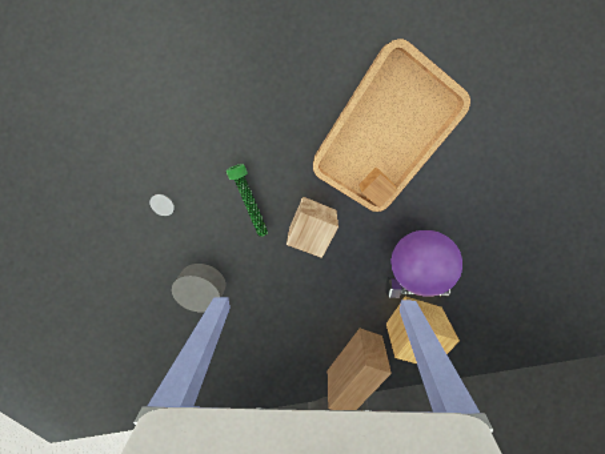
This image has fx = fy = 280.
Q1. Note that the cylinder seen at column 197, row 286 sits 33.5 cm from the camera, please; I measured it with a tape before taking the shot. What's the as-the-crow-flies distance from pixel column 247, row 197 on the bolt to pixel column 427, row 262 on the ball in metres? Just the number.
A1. 0.189

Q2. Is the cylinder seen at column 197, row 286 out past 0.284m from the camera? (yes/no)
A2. yes

